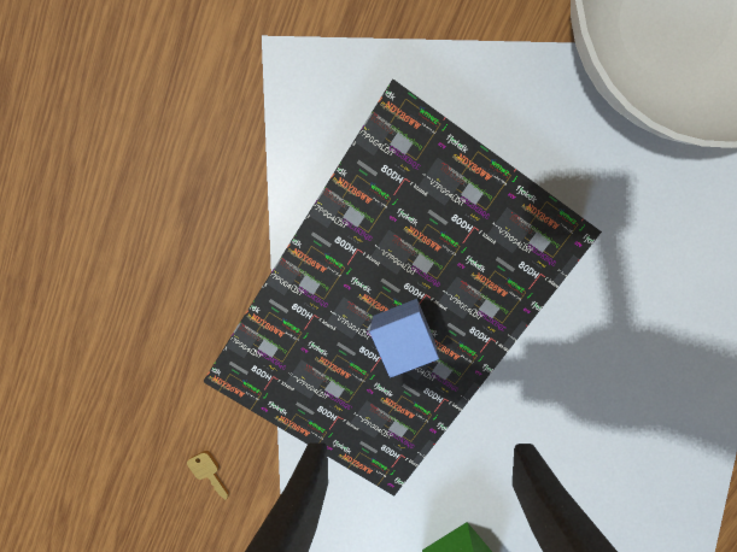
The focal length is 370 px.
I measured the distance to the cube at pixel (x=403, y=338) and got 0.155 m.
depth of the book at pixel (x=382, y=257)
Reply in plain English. The book at pixel (x=382, y=257) has a depth from the camera of 0.172 m.
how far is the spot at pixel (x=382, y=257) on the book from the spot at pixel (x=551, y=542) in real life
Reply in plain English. Measured point to point, the spot at pixel (x=382, y=257) on the book and the spot at pixel (x=551, y=542) are 0.12 m apart.
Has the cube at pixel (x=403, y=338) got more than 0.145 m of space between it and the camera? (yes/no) Yes.
